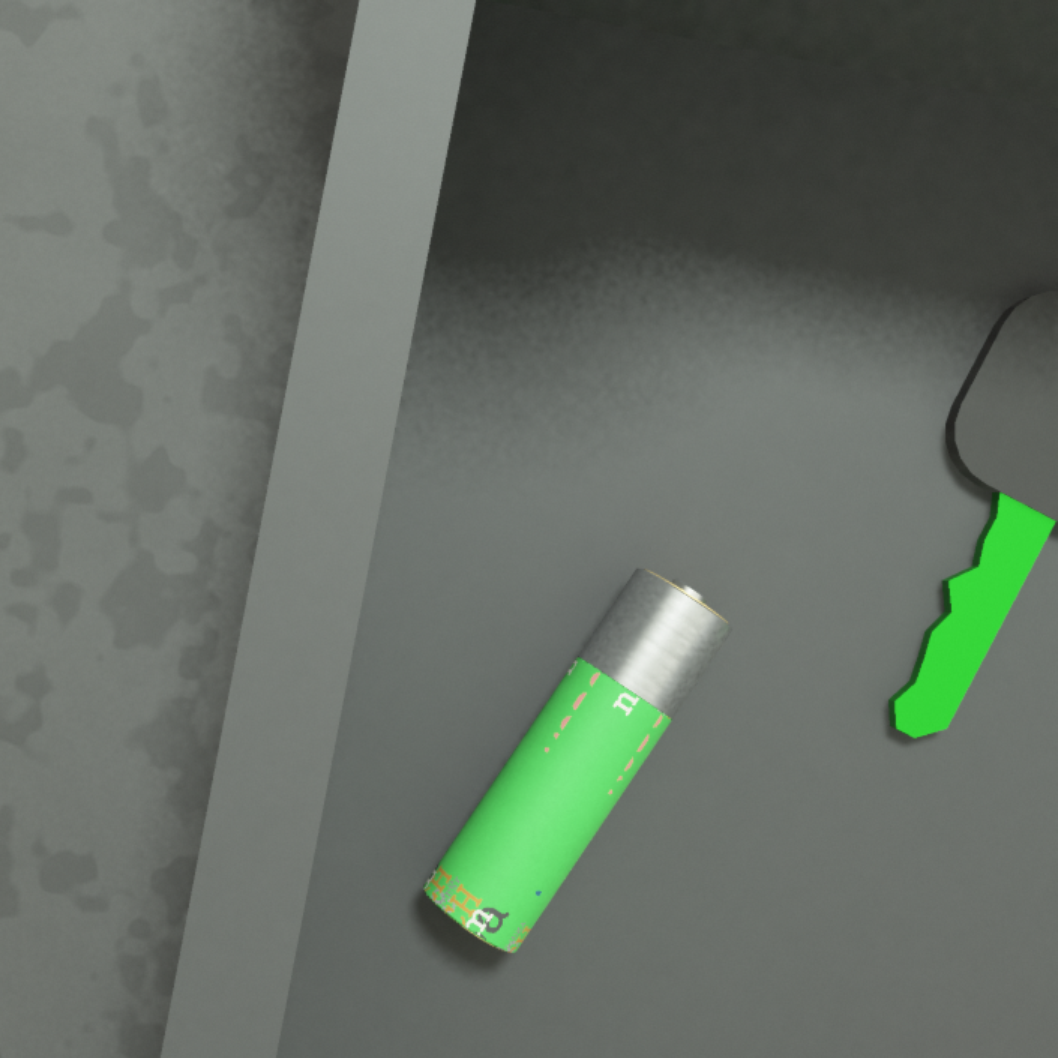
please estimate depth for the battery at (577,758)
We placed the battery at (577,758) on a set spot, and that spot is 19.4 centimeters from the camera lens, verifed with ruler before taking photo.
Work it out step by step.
Distance = 19.4 cm, as given
No estimate is needed, so the answer is 19.4 cm.
